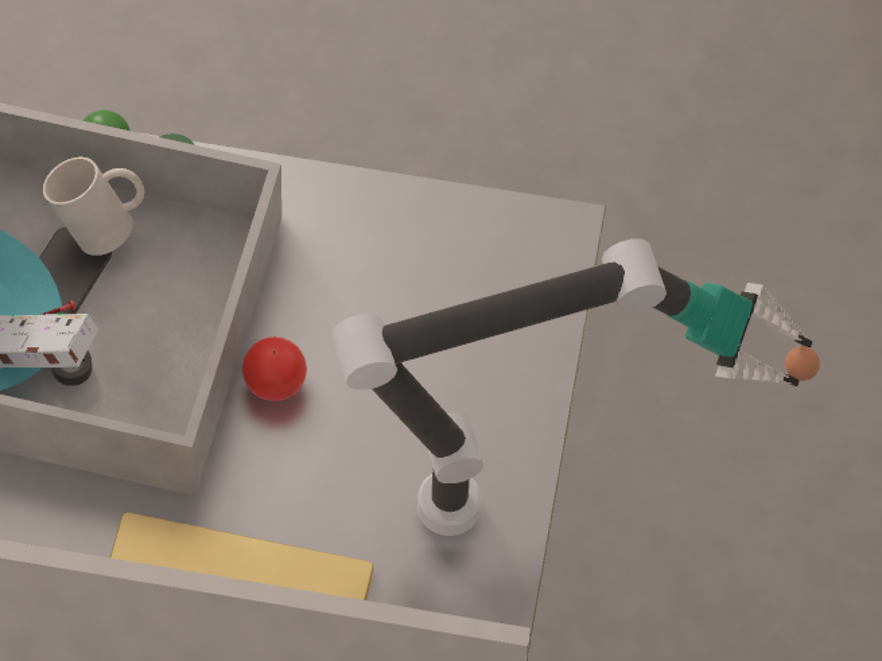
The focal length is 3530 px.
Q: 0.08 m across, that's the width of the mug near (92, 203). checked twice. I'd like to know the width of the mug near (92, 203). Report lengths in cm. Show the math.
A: Actual span = 8.0 cm (as stated)
There's nothing to calculate: the width is 8.0 cm.
